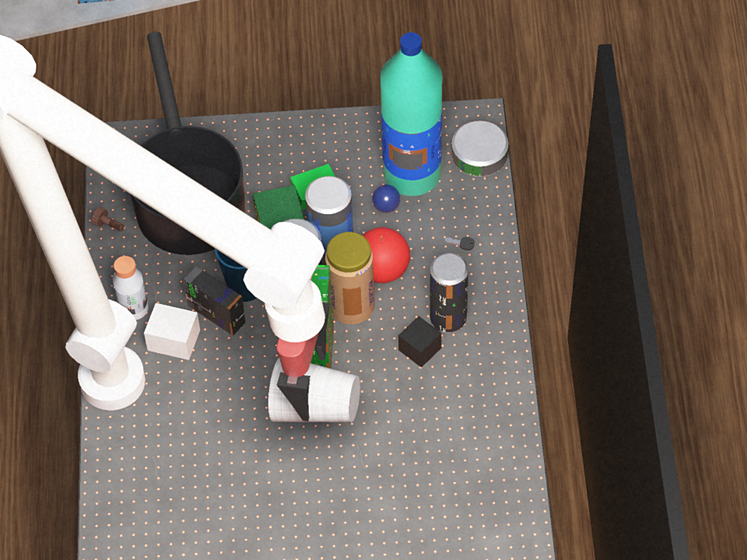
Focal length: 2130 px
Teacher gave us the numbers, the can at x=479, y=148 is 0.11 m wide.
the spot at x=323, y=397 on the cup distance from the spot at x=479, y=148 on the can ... 0.81 m
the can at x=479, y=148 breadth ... 0.11 m
